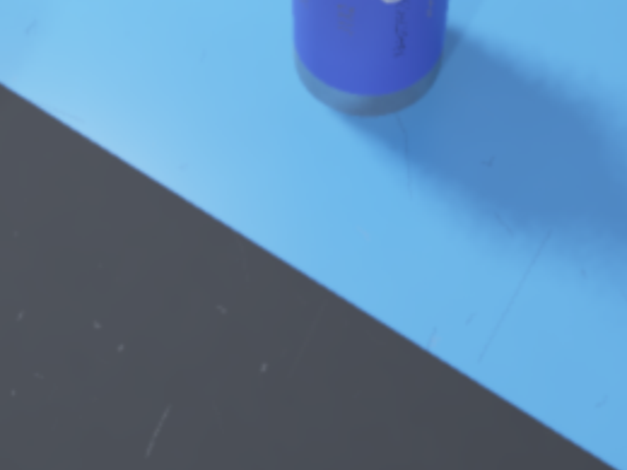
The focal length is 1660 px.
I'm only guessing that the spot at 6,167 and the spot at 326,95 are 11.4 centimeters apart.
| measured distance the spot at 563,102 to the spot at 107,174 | 17.8 centimeters |
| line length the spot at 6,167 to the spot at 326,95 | 12.6 centimeters |
